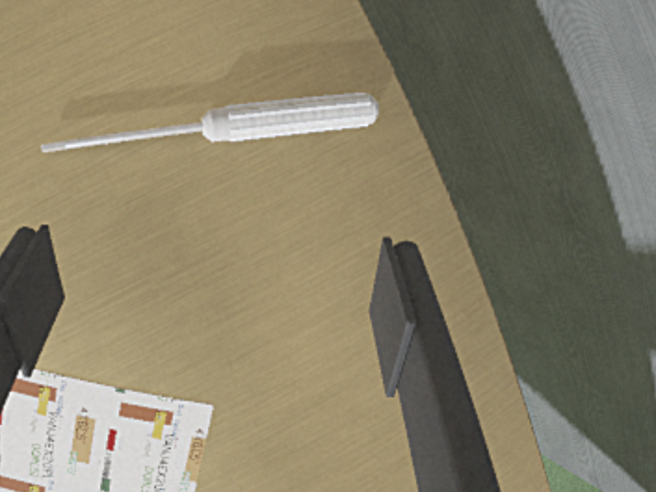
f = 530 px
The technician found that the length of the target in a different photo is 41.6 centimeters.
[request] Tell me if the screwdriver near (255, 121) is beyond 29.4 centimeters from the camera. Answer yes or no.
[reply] no
